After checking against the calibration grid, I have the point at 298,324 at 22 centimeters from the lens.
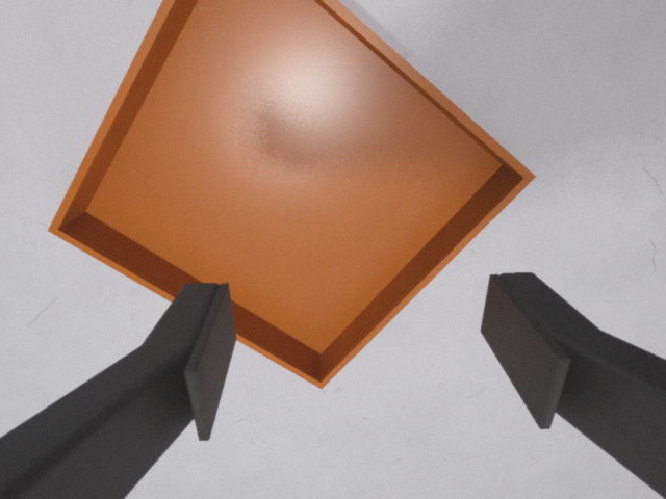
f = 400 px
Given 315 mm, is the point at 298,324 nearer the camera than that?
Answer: Yes
